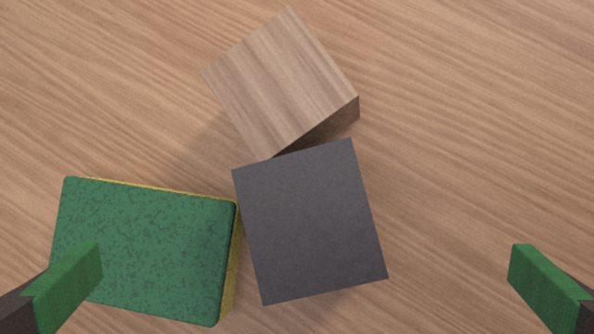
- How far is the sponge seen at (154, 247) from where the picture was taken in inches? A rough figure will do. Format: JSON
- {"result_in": 8}
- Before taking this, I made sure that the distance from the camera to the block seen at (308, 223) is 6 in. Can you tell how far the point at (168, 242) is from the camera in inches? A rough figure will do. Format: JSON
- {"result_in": 8}
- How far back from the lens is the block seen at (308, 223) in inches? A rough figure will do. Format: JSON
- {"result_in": 6}
